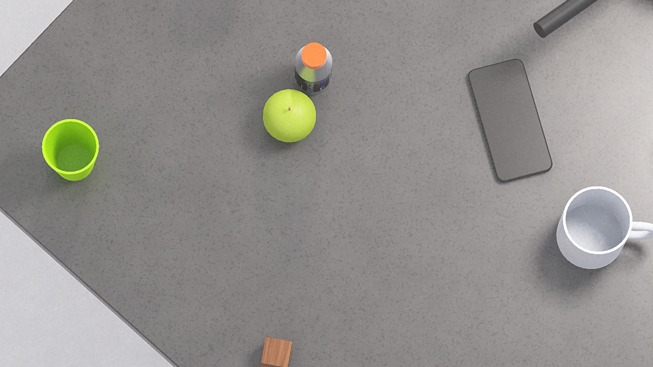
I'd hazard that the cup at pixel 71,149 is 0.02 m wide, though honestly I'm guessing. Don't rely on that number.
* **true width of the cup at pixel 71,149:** 0.07 m
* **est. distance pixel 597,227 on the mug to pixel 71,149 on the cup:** 0.65 m
